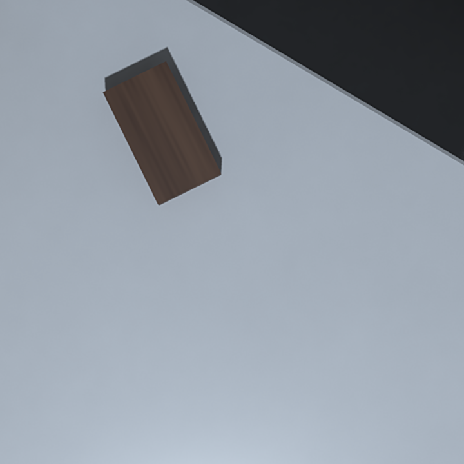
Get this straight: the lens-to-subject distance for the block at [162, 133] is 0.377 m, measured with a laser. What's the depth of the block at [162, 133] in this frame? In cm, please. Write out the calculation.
Depth = 37.7 cm (from the question)
No estimate is needed, so the answer is 37.7 cm.
